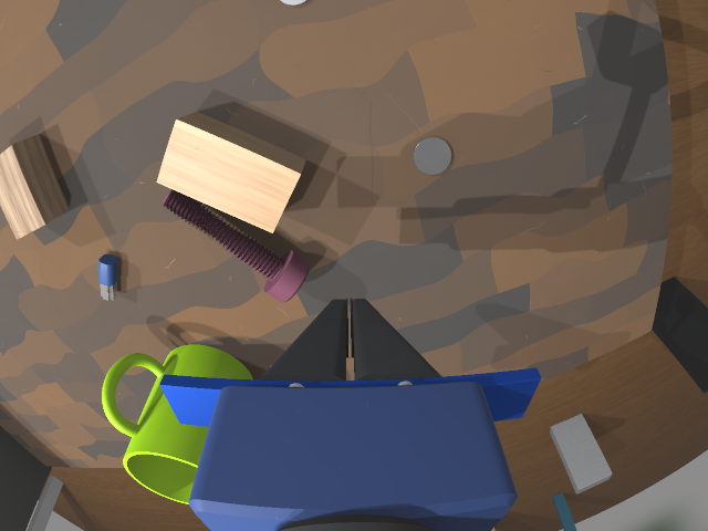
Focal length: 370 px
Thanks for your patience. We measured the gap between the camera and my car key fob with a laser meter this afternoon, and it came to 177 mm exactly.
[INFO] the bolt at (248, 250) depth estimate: 205 mm
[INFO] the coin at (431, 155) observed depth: 200 mm
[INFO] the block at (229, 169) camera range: 172 mm
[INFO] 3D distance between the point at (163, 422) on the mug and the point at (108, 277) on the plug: 106 mm
